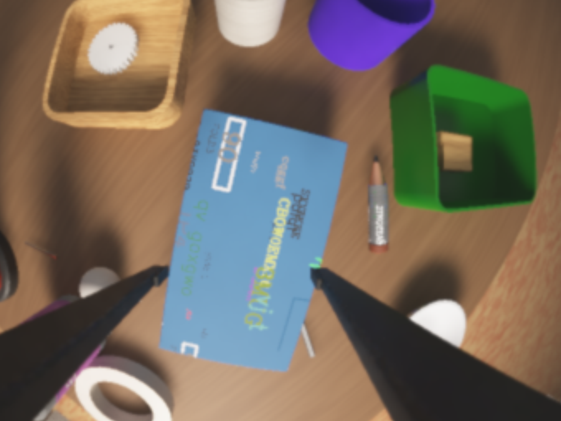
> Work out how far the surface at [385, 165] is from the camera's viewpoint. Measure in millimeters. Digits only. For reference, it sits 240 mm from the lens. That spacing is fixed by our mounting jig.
240
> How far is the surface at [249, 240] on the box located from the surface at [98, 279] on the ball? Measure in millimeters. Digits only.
129
